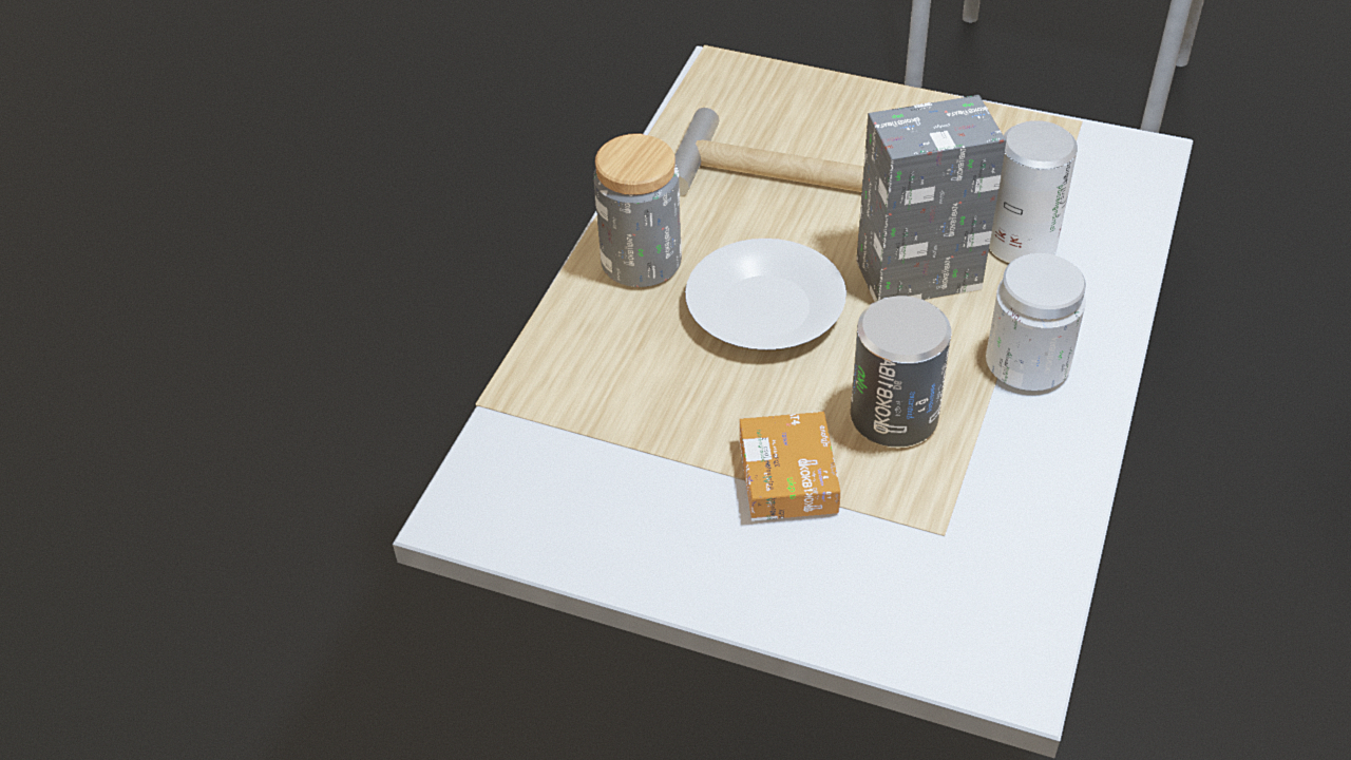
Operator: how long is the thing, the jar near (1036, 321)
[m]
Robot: 0.11m
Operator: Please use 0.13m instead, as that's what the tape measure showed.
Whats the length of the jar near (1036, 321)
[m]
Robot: 0.13m
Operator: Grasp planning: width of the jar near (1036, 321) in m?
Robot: 0.08m
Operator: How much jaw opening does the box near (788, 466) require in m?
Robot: 0.08m
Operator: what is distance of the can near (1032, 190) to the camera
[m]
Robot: 1.51m
